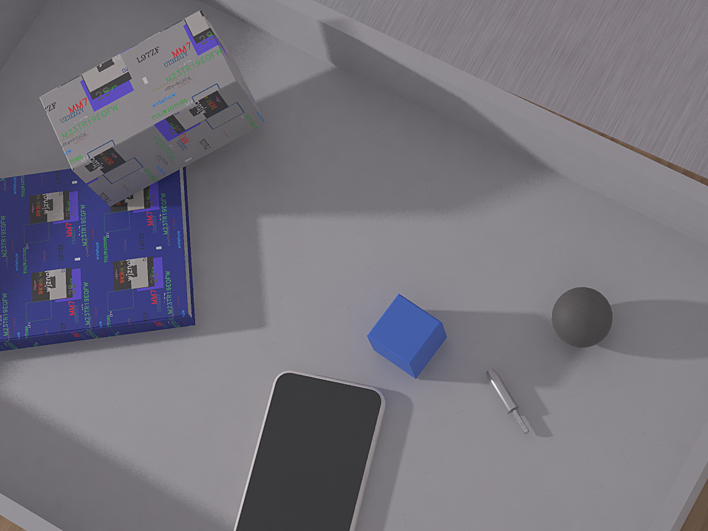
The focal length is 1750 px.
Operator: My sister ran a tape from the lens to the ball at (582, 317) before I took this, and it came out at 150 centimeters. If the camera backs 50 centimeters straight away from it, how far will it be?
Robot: 200 centimeters
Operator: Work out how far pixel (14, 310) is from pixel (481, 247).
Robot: Approximately 43.1 centimeters
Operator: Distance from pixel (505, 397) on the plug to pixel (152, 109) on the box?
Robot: Approximately 39.9 centimeters
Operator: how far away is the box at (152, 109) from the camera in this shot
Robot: Approximately 153.3 centimeters
